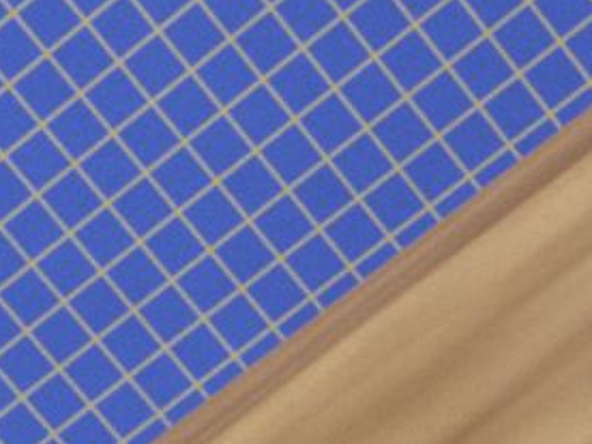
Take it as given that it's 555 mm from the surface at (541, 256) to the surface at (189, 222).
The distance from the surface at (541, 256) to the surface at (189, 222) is 555 mm.
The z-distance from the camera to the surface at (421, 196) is 630 mm.
